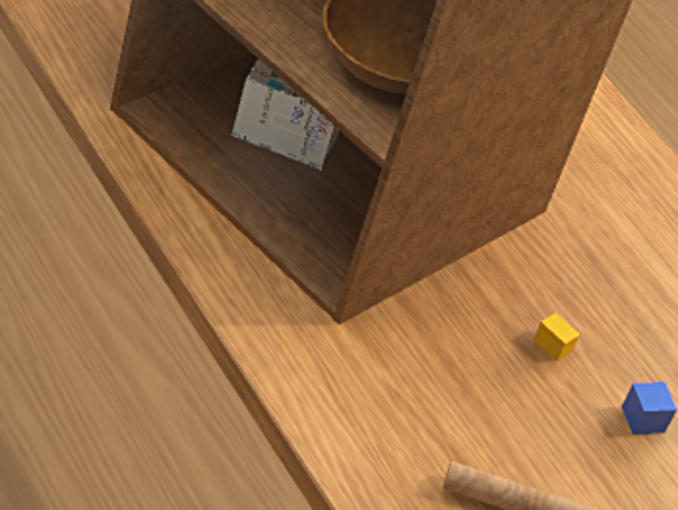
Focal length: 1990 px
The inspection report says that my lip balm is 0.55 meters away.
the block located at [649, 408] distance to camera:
1.8 meters.
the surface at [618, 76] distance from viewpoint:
3.5 meters.
